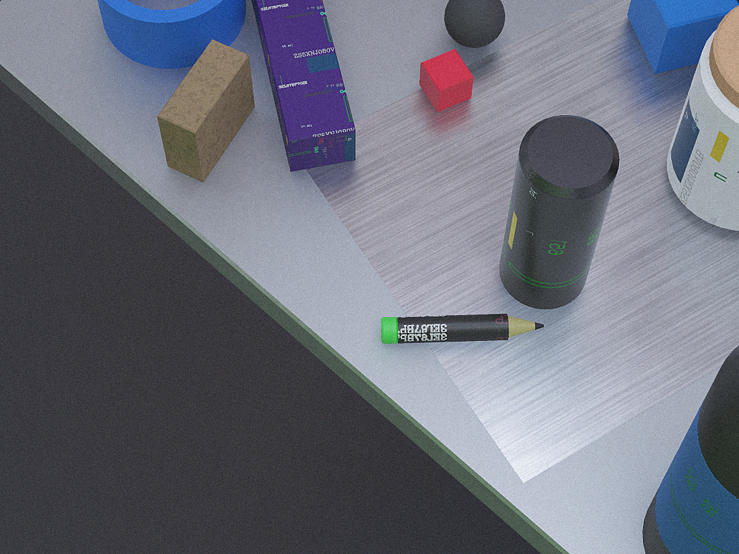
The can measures 52mm across.
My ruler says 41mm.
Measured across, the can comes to 41mm.
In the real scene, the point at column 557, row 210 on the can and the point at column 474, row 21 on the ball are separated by 167mm, point to point.
